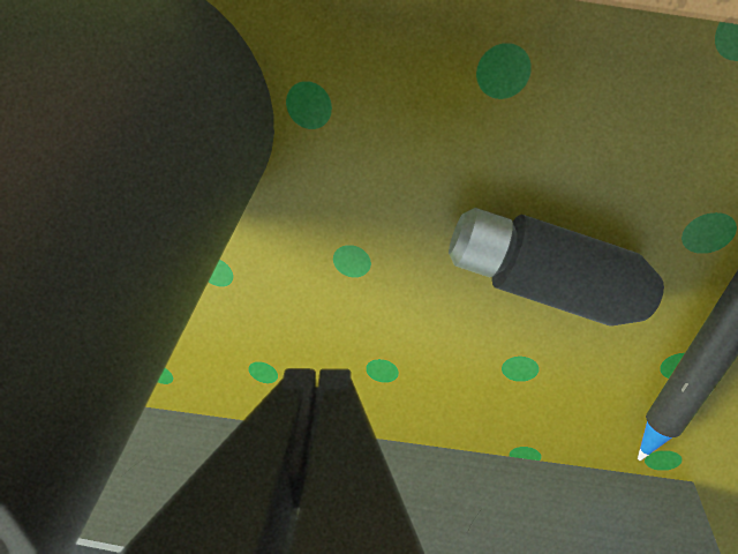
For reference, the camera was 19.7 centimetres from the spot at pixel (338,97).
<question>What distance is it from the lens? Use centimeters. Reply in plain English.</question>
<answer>Seen from the camera, the spot at pixel (338,97) lies at a depth of 19.7 centimetres.</answer>
